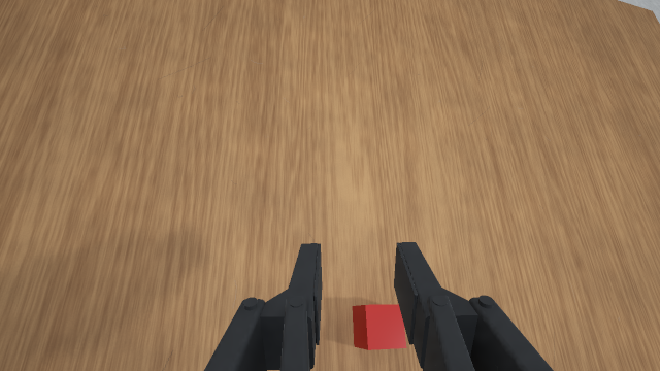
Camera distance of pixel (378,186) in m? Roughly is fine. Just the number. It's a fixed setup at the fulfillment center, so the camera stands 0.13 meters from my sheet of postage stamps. 0.3
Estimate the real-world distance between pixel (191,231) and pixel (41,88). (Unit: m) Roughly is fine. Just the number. 0.17
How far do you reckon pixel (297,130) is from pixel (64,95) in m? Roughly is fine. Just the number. 0.19
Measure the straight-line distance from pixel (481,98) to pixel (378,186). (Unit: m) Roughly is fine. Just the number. 0.19
